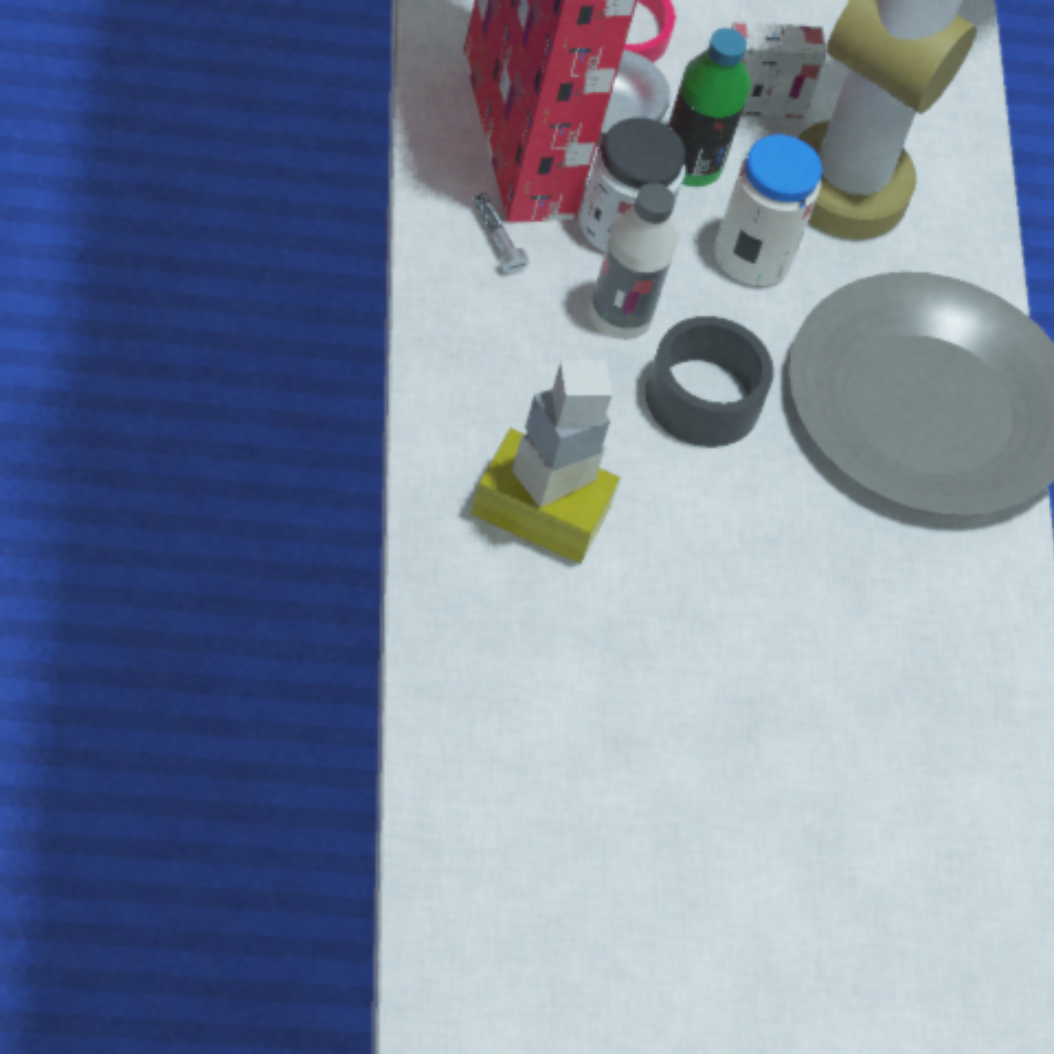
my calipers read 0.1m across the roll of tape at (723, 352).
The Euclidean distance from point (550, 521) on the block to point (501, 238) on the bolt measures 0.3m.
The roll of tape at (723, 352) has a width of 0.1m.
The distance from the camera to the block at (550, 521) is 2.9m.
